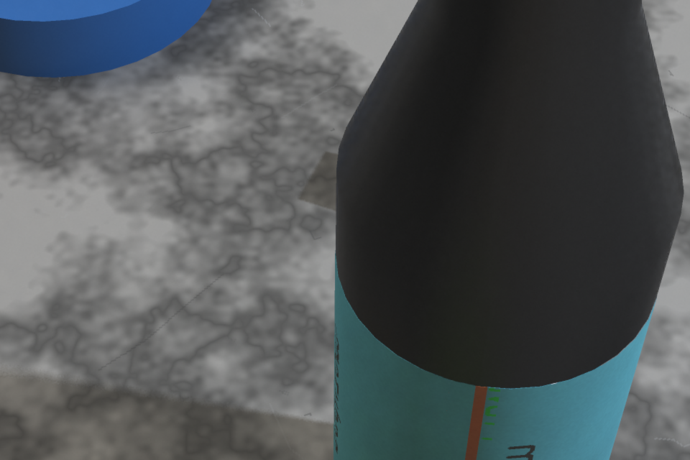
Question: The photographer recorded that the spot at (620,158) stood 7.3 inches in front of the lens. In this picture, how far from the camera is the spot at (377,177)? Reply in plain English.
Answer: The camera is 7.7 inches from the spot at (377,177).

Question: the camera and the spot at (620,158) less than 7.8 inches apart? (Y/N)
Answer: Y

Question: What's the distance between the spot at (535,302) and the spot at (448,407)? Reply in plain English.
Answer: Straight line: 1.2 inches.

